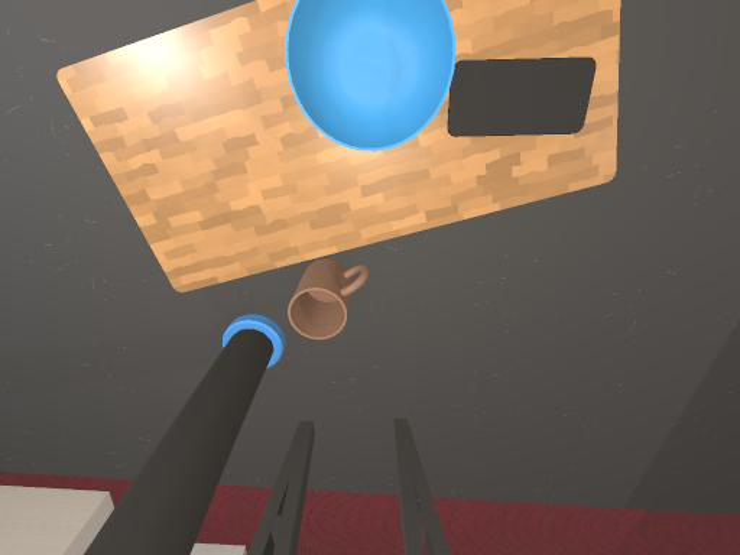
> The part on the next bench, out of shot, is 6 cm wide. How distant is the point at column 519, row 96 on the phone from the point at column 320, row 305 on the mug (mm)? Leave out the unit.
357
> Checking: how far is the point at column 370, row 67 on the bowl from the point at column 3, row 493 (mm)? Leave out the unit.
2690
